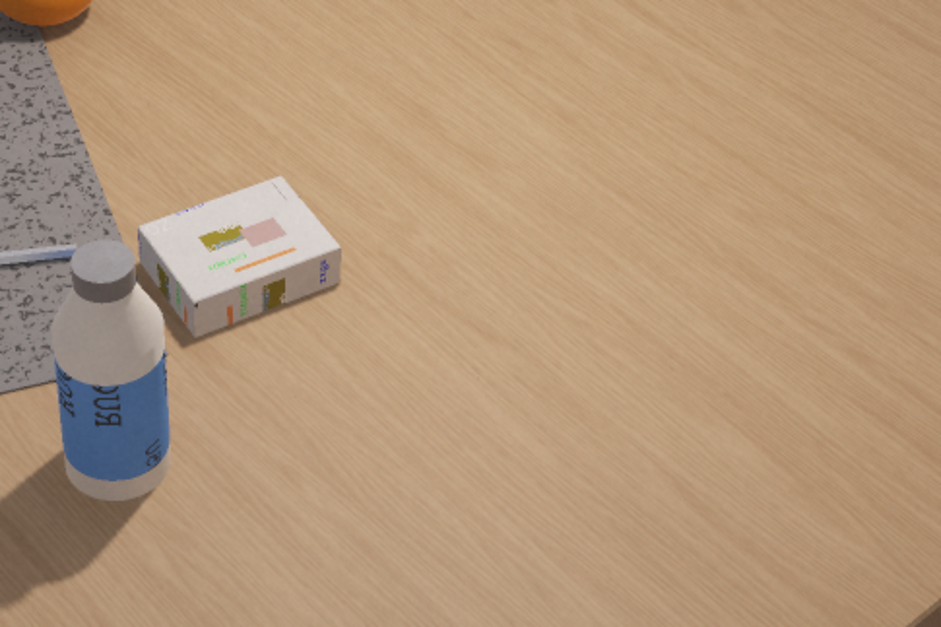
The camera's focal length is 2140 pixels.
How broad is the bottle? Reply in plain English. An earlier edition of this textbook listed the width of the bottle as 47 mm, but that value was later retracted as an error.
Looks like 52 mm.
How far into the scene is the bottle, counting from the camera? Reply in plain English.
It's roughly 1014 mm from the lens.
